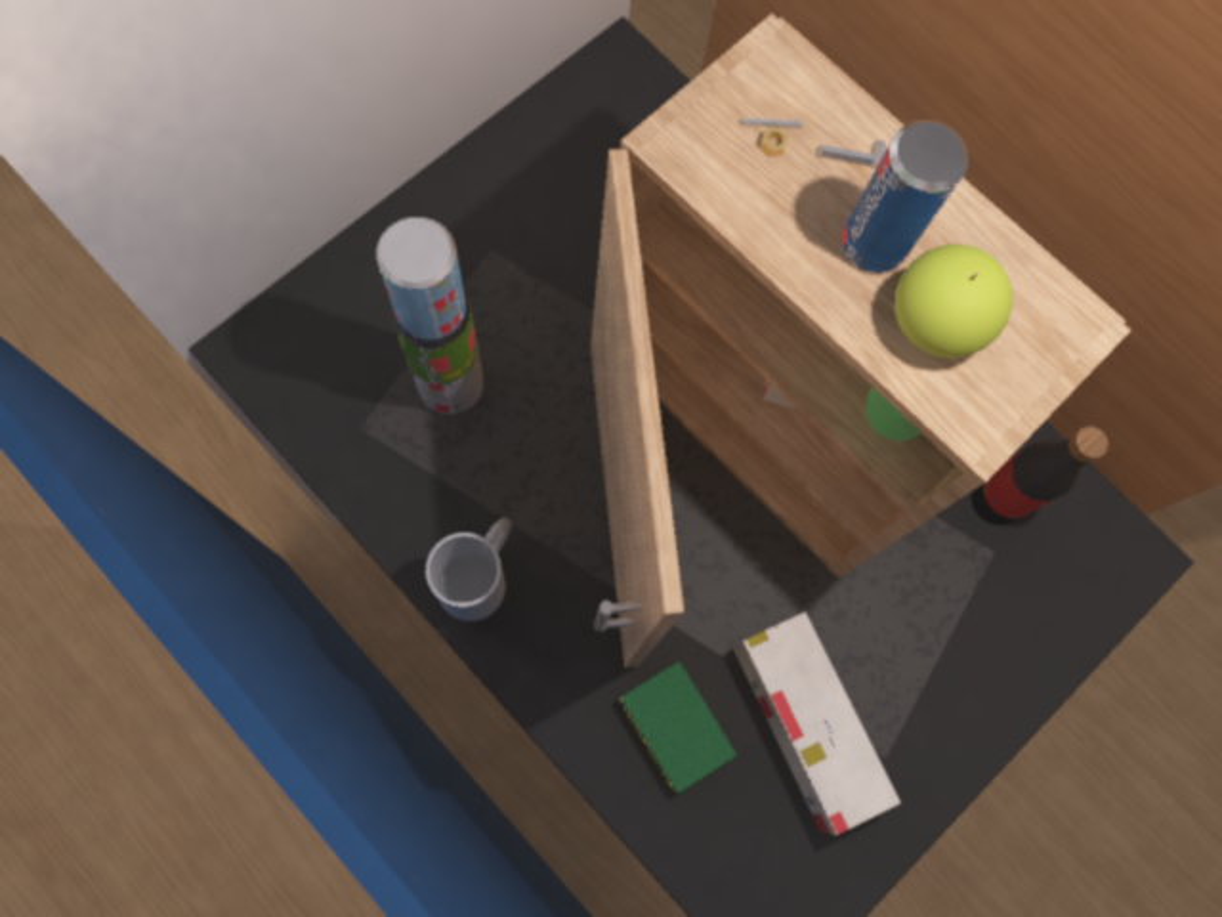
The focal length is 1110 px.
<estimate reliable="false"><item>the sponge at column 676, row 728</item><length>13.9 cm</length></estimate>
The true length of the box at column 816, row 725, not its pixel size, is 20.5 cm.
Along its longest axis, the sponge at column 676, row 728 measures 11.1 cm.
